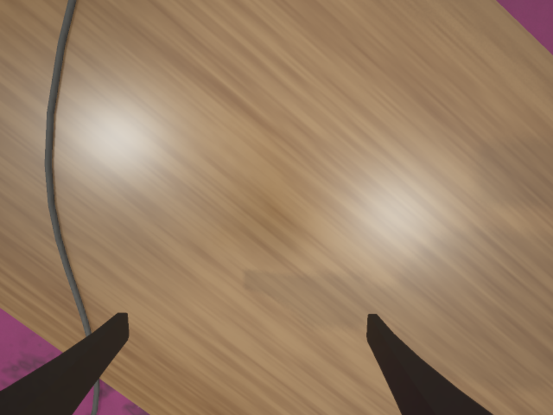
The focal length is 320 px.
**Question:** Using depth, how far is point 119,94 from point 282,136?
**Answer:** 0.094 m.

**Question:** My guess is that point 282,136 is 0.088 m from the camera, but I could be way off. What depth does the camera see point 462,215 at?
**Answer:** 0.185 m.

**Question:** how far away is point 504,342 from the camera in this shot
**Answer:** 0.197 m.

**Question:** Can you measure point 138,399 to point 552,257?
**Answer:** 0.273 m.

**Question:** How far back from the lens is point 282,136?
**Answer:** 0.18 m.

